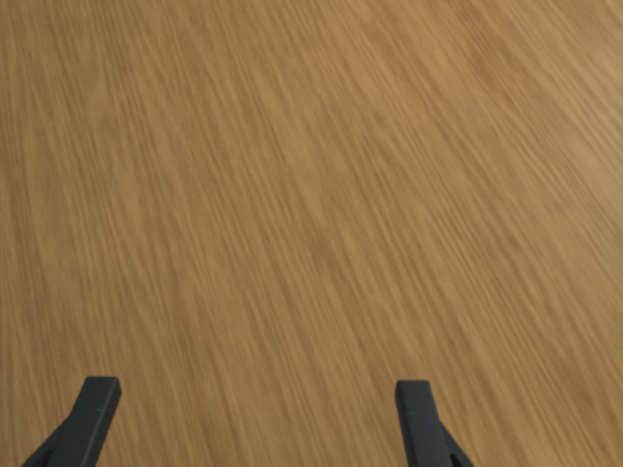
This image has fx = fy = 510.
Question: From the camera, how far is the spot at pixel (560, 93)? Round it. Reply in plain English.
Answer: About 30 centimeters from the camera.

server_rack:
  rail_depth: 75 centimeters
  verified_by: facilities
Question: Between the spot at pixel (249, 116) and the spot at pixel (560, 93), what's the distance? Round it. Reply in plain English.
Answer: It's about 18 centimeters.

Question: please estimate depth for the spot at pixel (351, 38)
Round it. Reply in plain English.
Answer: The spot at pixel (351, 38) sits about 33 centimeters away.

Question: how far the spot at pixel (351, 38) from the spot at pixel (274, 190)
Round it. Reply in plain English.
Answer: That's roughly 12 centimeters.

